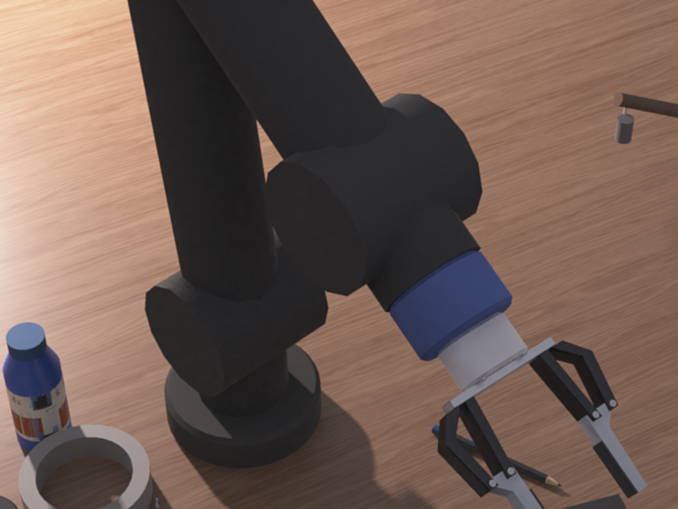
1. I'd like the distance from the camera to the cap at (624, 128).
52.9 inches.
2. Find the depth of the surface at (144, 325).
56.3 inches.
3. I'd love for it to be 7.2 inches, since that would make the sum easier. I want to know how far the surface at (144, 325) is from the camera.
56.3 inches.
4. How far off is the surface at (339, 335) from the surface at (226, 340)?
8.7 inches.
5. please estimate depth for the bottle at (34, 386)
50 inches.
